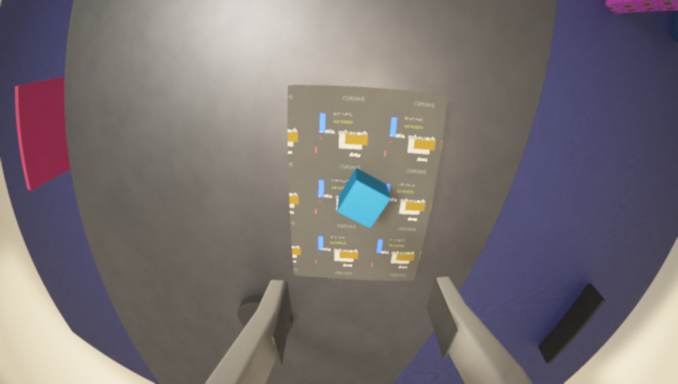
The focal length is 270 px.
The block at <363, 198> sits 23.3 cm from the camera.
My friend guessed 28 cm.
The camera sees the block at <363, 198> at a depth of 23.3 cm.
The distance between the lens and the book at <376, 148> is 25 cm.
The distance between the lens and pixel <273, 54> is 24.4 cm.
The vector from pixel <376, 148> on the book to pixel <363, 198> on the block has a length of 5.3 cm.
